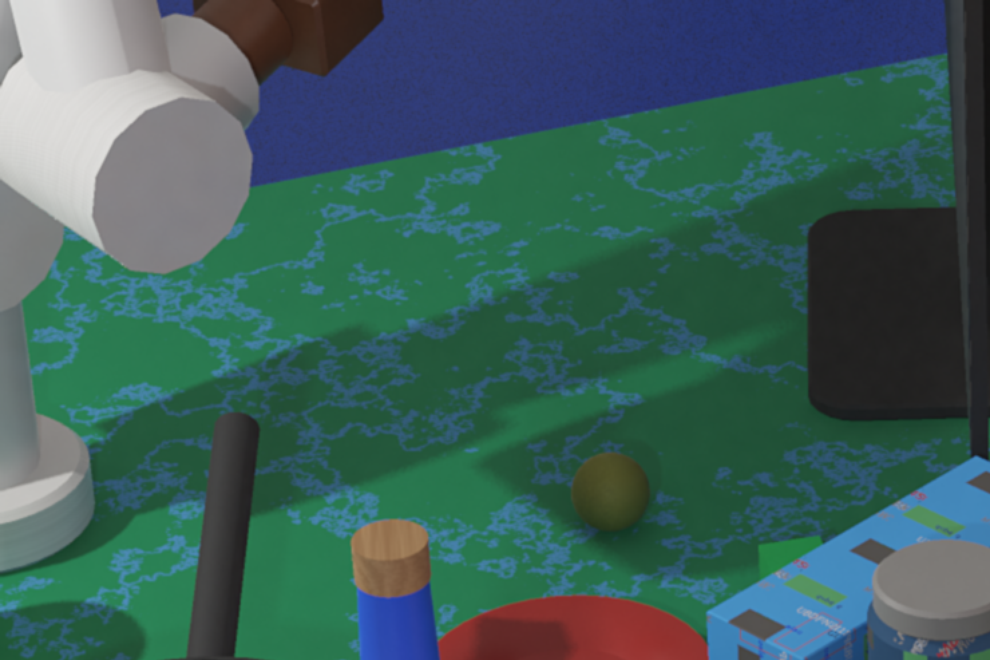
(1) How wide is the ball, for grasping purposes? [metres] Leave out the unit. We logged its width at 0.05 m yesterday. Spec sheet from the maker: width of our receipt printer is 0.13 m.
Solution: 0.05
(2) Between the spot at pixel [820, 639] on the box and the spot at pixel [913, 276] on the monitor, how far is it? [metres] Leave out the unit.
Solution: 0.66
